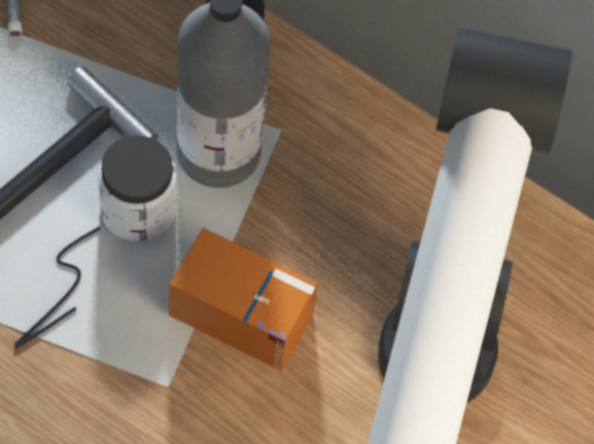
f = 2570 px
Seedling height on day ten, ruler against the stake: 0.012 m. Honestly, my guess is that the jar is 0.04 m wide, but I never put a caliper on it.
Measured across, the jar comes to 0.08 m.
